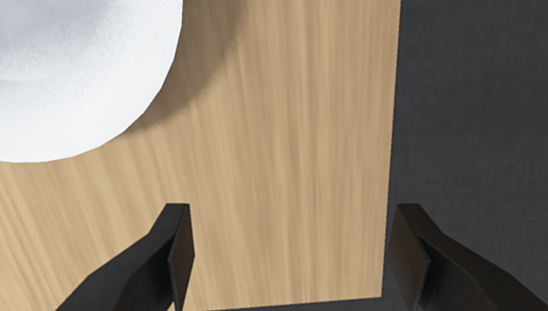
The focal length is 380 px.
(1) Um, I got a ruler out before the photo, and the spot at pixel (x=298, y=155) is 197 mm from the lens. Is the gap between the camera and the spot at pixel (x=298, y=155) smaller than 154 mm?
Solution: no
